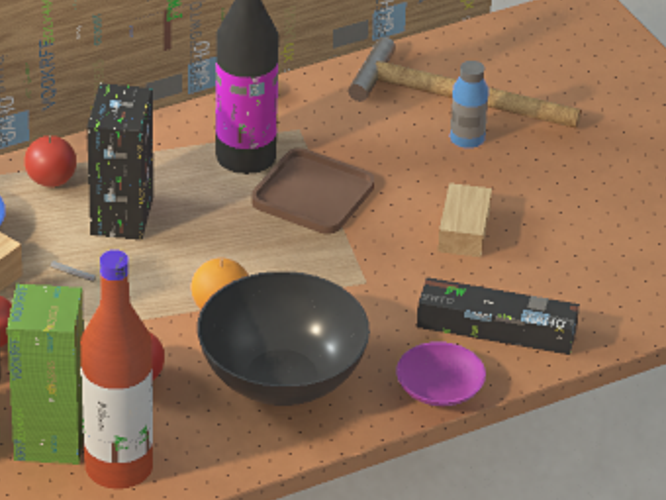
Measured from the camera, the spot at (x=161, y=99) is 14 ft away.
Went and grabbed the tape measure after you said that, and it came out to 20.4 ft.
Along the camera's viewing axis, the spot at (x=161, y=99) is 20.4 ft out.
